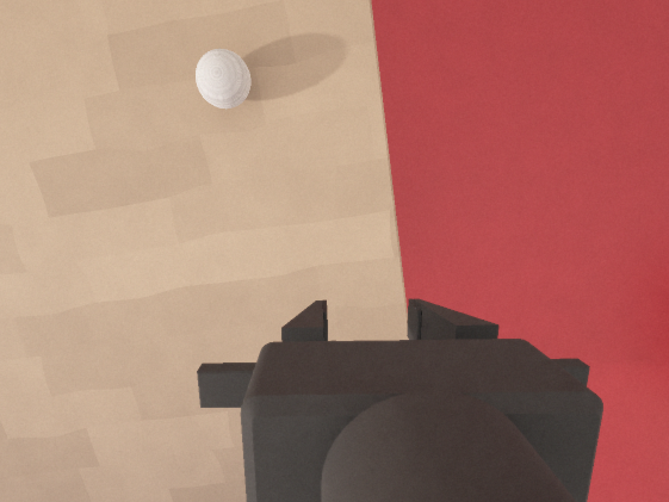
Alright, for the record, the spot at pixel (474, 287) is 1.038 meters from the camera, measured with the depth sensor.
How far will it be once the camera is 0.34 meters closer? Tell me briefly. That would be 0.698 meters.
